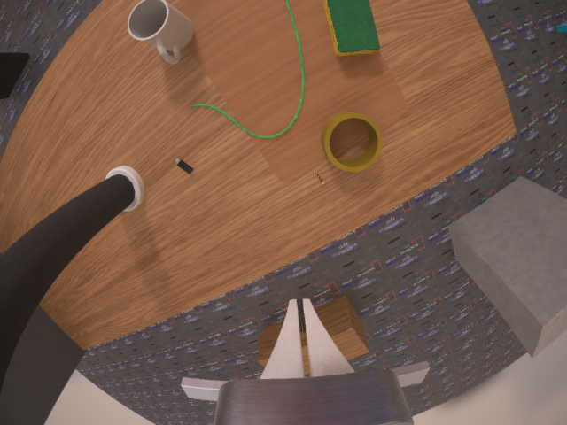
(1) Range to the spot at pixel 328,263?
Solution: 1.584 m
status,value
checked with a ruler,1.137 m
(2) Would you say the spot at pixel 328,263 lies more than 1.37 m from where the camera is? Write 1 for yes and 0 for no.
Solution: 0
